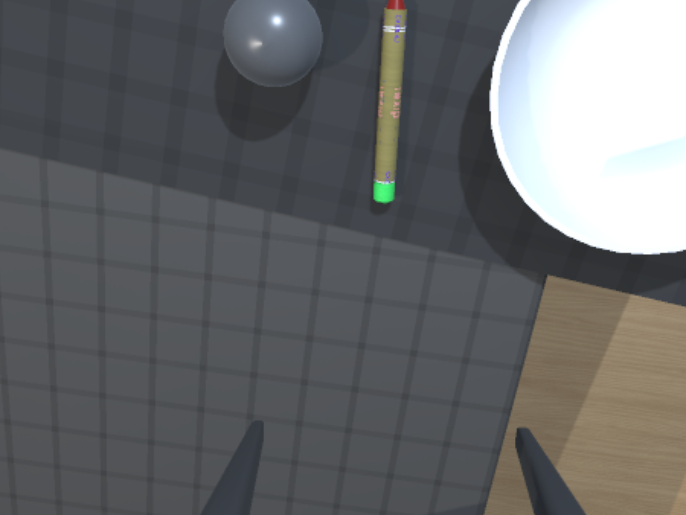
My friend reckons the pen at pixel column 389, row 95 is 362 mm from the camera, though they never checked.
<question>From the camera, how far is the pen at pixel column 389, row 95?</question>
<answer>approx. 302 mm</answer>
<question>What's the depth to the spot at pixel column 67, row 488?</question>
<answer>approx. 420 mm</answer>
